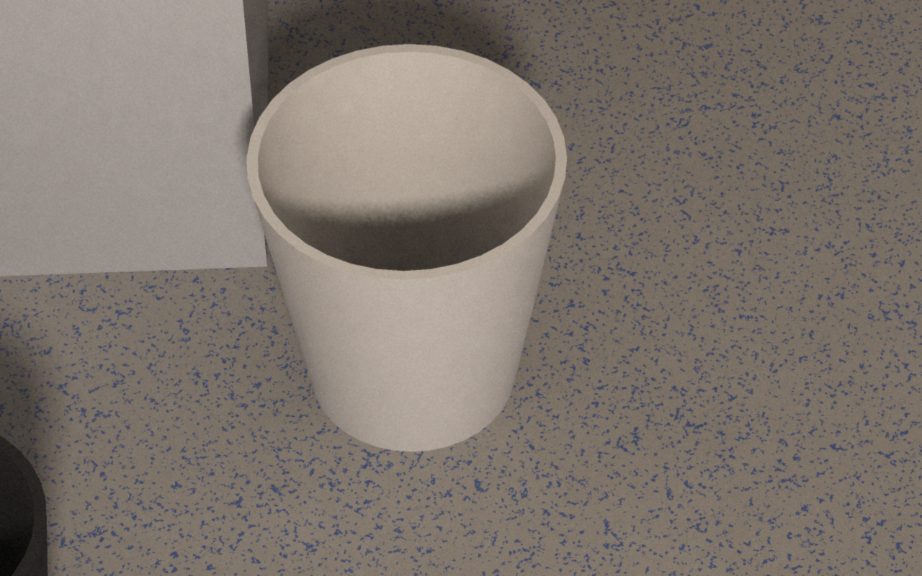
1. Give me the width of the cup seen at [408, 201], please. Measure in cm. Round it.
8 centimeters or so.
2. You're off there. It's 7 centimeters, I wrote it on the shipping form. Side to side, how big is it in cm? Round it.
7 centimeters, as you mentioned.
